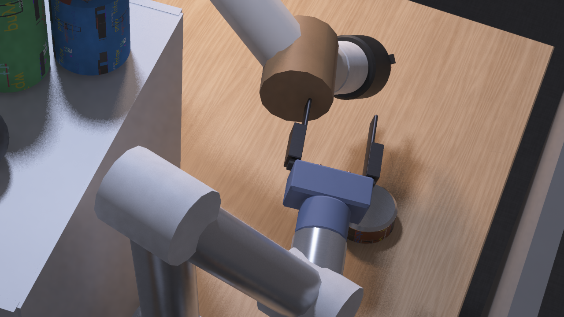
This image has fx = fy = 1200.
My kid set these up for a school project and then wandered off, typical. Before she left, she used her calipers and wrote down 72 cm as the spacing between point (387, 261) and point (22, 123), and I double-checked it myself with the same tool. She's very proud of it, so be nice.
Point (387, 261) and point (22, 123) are 72 cm apart.
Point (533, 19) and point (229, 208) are 235.5 cm apart.
